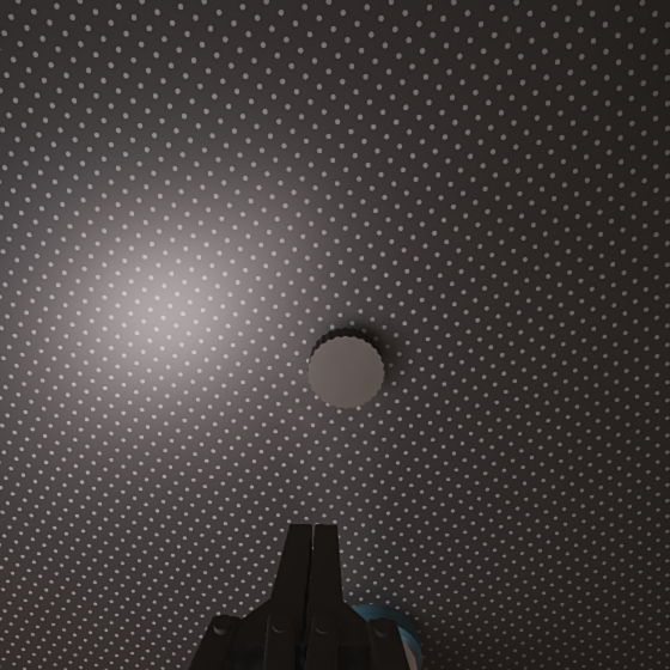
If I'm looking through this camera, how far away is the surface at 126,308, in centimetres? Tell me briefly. Roughly 33.9 cm.
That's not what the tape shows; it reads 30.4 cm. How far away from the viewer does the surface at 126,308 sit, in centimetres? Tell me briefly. The depth is 30.4 cm.
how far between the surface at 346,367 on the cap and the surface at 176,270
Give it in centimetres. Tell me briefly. Straight line: 12.5 cm.
